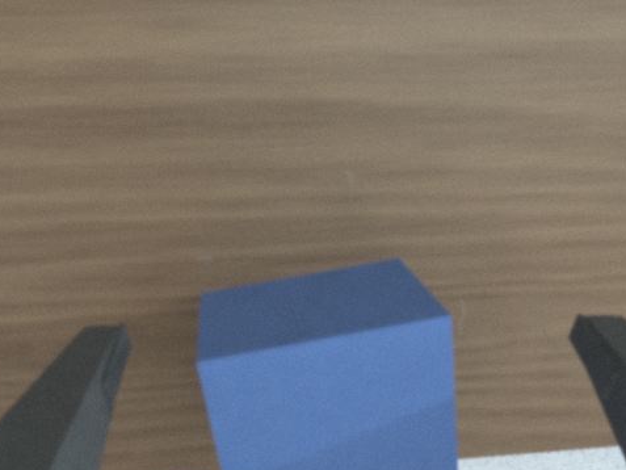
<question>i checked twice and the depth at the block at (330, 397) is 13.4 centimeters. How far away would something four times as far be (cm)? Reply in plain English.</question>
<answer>That would be 53.6 centimeters.</answer>
